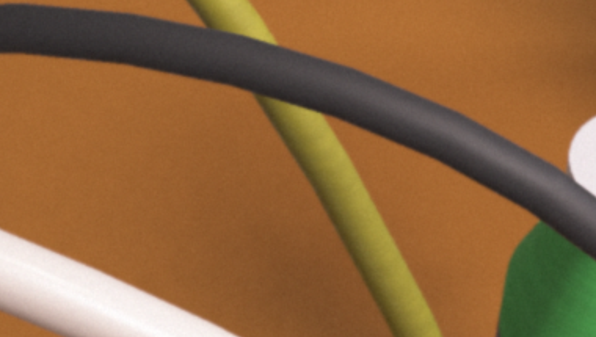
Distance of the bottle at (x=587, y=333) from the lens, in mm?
522 mm

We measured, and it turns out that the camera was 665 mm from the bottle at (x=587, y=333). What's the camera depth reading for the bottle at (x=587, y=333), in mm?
665 mm

